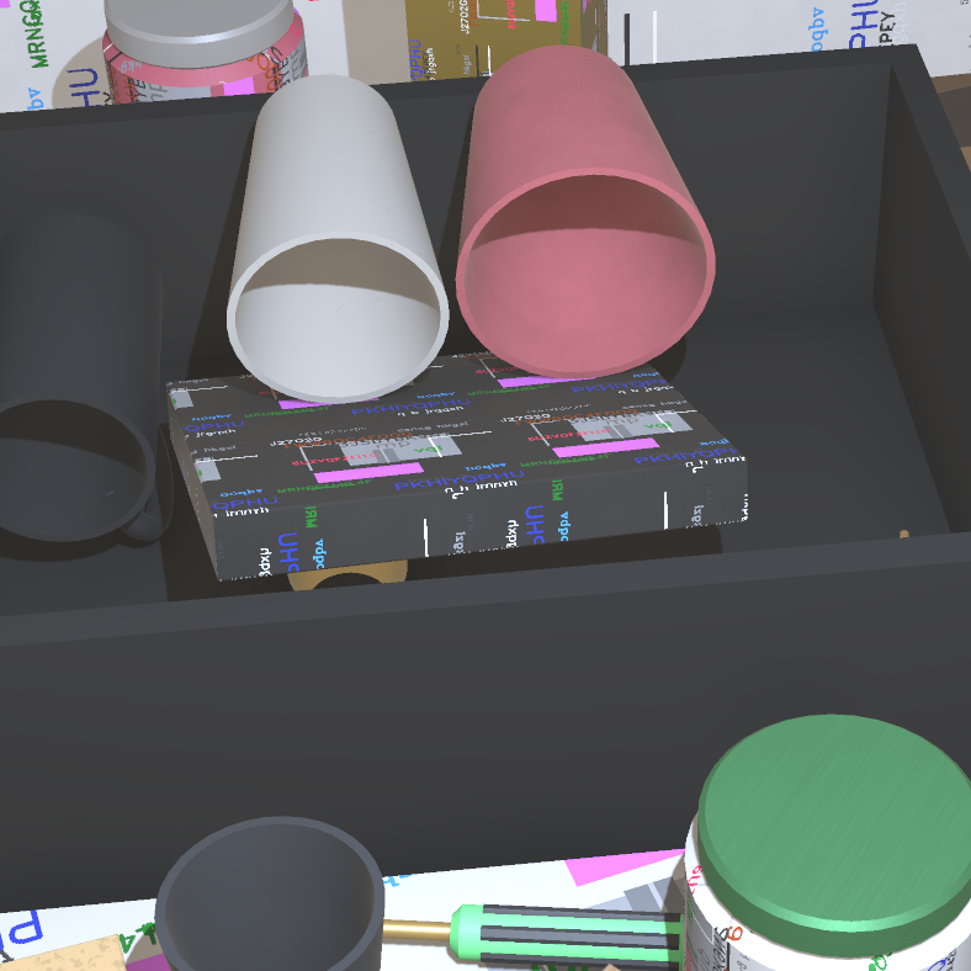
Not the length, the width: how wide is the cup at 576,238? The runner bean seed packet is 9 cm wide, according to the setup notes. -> 9 cm.
